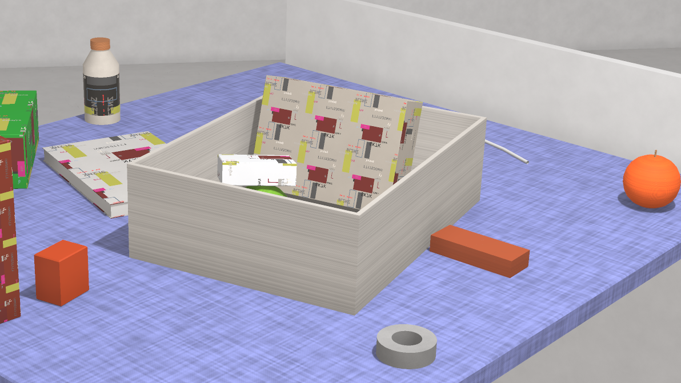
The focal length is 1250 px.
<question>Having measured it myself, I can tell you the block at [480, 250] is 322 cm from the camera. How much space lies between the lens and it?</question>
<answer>322 cm</answer>
